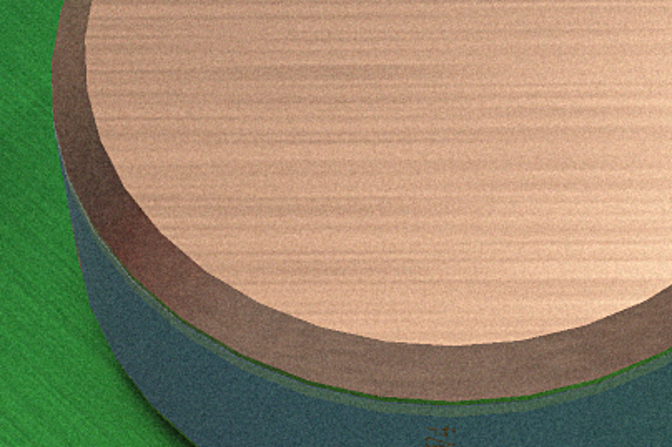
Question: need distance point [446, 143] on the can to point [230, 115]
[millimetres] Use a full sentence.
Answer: In the real scene, point [446, 143] on the can and point [230, 115] are separated by 23 millimetres, point to point.

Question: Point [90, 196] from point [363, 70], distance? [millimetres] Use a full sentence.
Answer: A straight line from point [90, 196] to point [363, 70] would be 32 millimetres long.

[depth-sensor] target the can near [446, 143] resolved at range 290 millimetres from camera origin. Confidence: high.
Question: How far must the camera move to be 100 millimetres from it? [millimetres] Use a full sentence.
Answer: It works out to 190 millimetres.

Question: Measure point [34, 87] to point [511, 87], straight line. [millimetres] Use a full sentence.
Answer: In the real scene, point [34, 87] and point [511, 87] are separated by 72 millimetres, point to point.

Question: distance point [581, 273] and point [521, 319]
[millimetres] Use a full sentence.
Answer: Measured in 3D, the distance from point [581, 273] to point [521, 319] is 8 millimetres.

